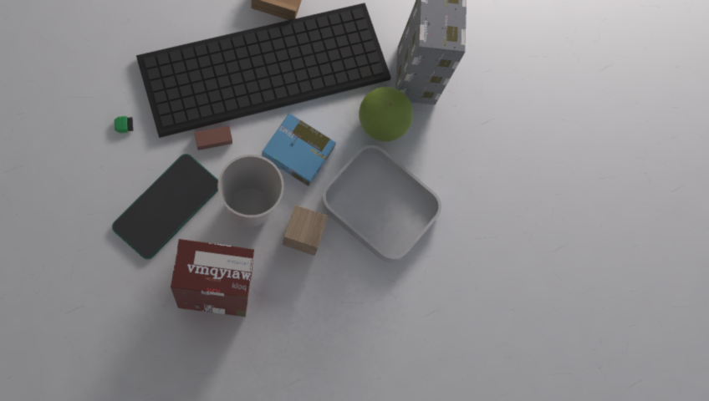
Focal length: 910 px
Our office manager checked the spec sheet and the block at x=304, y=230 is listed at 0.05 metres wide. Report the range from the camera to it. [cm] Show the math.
Actual size = 5.0 cm, as given
Endpoints: (288, 225), (321, 235)
Size in pixels = √((321 − 288)² + (235 − 225)²) = 34 px
Distance = focal length × actual size ÷ size in pixels = 910 × 5.0 ÷ 34 = 133.8 cm
